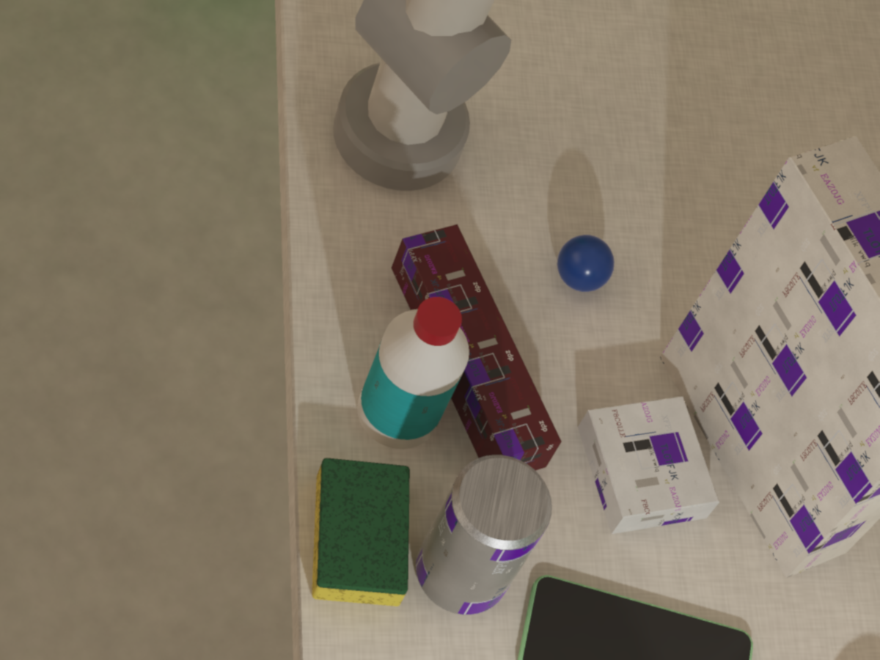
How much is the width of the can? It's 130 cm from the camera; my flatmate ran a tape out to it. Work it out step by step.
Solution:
Depth ≈ 130.0 cm, as given
Endpoints: (438, 511), (526, 558)
Apparent size = √((526 - 438)² + (558 - 511)²) = 100 px
Focal length ≈ 2040 px
Actual size = depth × apparent size / focal length = 130.0 × 100 / 2040 = 6.4 cm
